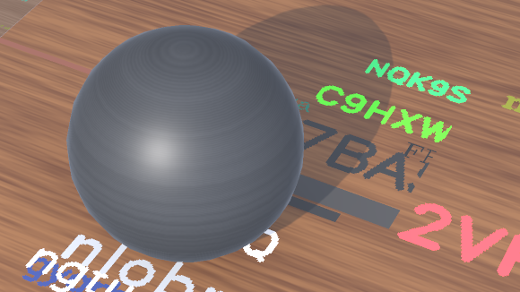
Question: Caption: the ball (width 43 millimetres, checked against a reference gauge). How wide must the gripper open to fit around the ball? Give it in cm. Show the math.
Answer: Real span ≈ 4.3 cm (given)
There's nothing to calculate: the width is 4.3 cm.
